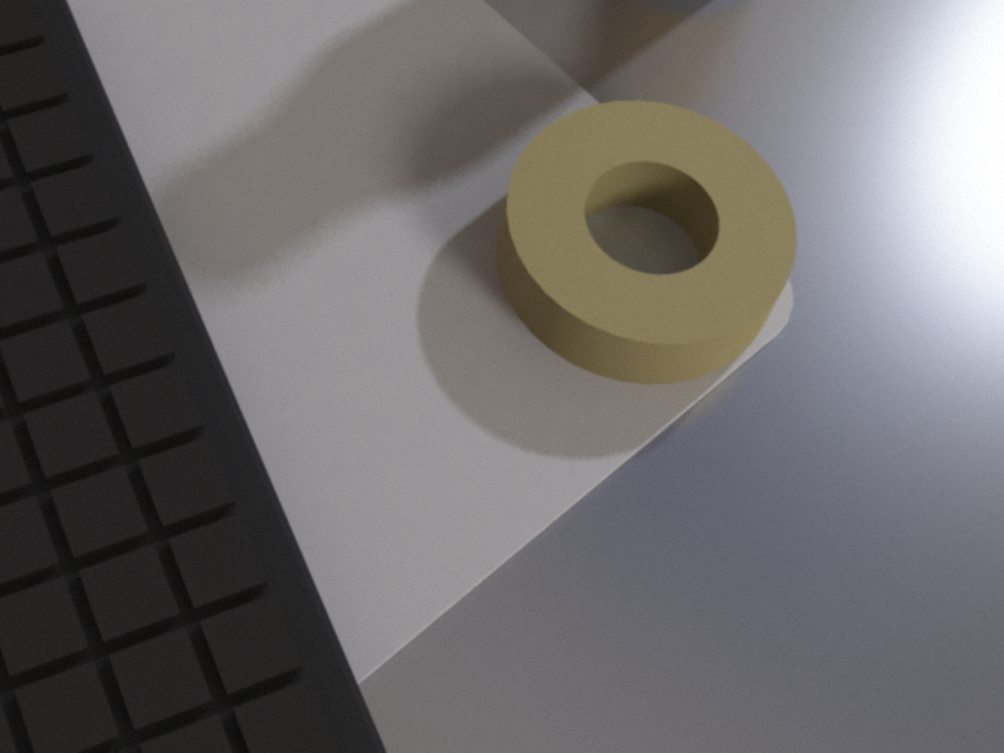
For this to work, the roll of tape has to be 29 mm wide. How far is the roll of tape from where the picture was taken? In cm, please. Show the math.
Physical size ≈ 6.7 cm
Edges: (503, 207), (787, 278)
Apparent size = √((787 − 503)² + (278 − 207)²) = 293 px
Focal length ≈ 1680 px
Distance from the camera = focal length × physical size ÷ apparent size = 1680 × 6.7 ÷ 293 = 38.4 cm
